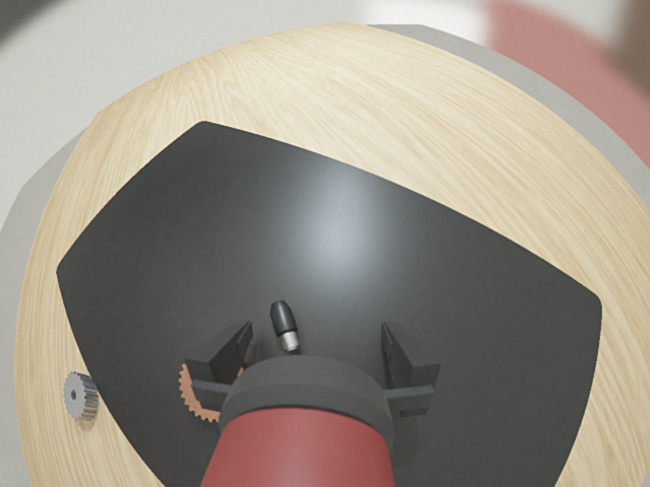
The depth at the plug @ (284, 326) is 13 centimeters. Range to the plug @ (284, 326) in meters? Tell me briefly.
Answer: The camera is 0.13 m from the plug @ (284, 326).
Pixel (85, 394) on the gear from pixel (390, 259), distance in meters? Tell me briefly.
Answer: Straight line: 0.246 m.
